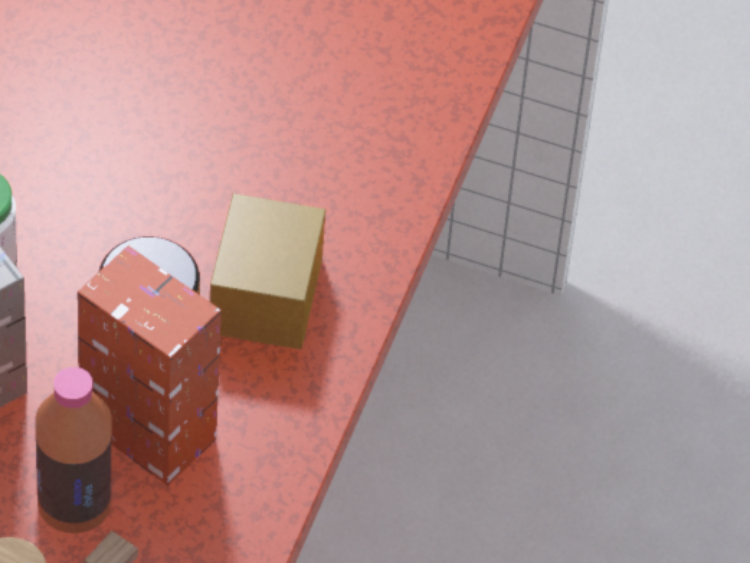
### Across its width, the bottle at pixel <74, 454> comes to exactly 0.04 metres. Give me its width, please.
0.04 metres

